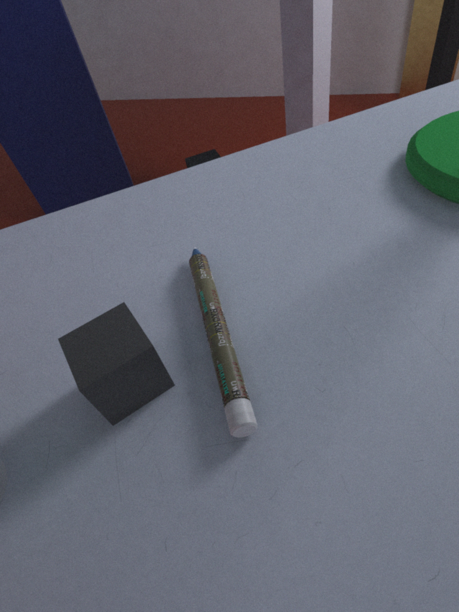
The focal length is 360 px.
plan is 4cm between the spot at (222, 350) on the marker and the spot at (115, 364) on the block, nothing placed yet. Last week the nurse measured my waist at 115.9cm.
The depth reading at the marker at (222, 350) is 18.8cm.
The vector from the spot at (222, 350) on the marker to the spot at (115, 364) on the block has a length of 5.4cm.
